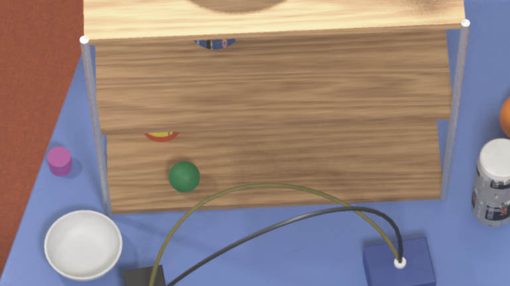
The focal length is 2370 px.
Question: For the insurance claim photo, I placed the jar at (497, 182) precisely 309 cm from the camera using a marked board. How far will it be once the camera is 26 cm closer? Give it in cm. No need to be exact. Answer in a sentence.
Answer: It works out to 283 cm.

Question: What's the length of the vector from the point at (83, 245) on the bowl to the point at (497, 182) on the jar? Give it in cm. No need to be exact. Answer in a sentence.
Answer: The straight-line distance between the point at (83, 245) on the bowl and the point at (497, 182) on the jar is 56 cm.

